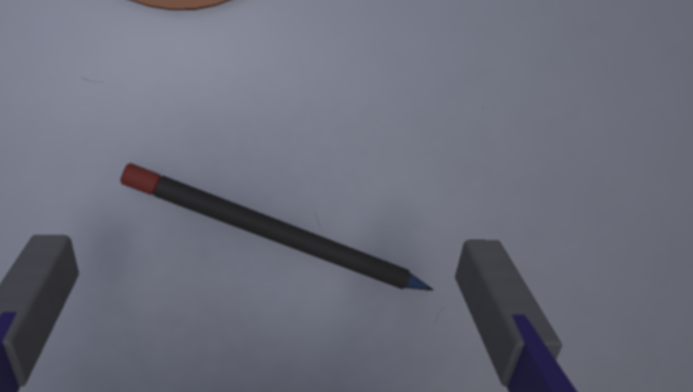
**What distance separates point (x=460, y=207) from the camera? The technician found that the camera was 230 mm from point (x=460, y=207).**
230 mm

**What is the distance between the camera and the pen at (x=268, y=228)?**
200 mm

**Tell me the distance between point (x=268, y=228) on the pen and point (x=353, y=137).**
52 mm

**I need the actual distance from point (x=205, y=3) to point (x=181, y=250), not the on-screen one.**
97 mm

